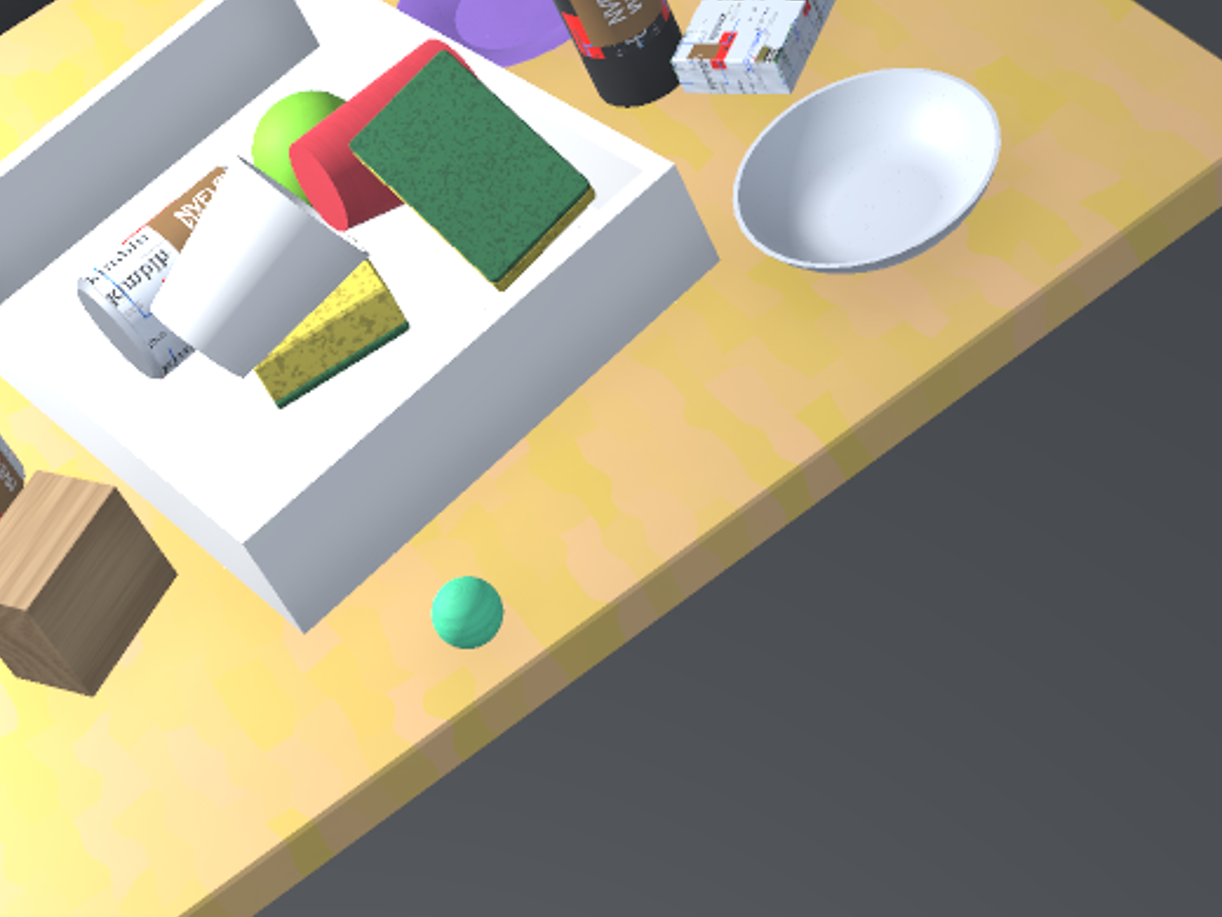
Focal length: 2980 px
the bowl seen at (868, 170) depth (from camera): 5.4 feet
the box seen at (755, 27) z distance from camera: 5.6 feet
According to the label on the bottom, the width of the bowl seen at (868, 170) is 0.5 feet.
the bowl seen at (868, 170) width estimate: 0.5 feet
